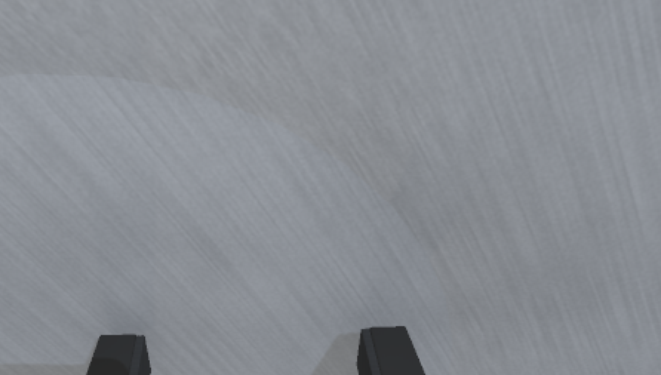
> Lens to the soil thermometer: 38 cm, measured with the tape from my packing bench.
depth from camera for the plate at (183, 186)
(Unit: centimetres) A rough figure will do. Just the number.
10
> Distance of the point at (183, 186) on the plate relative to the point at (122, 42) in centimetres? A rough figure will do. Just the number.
3
